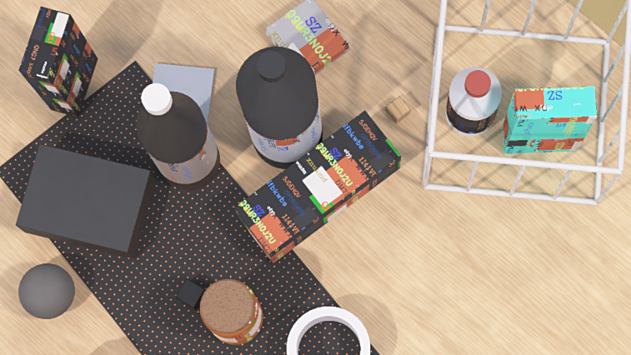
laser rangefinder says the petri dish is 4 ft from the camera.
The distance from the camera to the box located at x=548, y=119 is 5.6 ft.
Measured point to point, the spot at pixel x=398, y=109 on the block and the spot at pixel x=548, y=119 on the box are 0.7 ft apart.
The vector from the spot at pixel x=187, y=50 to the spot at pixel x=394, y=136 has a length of 0.9 ft.
